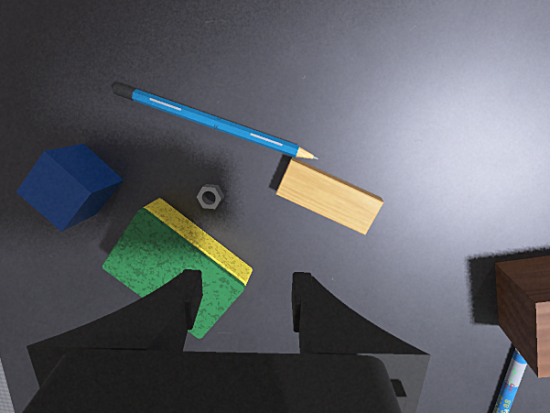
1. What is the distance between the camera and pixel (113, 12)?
236 mm
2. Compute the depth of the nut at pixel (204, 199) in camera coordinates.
260 mm
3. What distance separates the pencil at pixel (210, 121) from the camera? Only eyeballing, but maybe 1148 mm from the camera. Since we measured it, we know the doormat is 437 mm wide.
240 mm
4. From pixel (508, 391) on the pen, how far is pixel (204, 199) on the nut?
272 mm
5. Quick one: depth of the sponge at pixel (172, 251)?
246 mm
